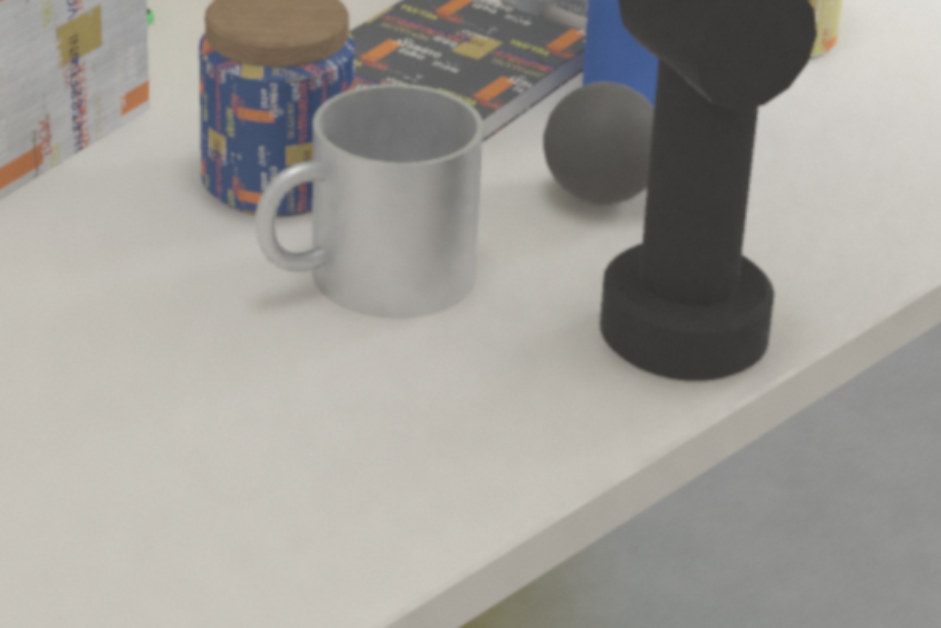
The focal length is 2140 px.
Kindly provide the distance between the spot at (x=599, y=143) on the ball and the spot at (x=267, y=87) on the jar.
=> 18.2 centimeters.
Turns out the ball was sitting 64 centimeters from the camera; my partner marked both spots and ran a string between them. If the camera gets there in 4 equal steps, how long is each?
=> 16 centimeters.
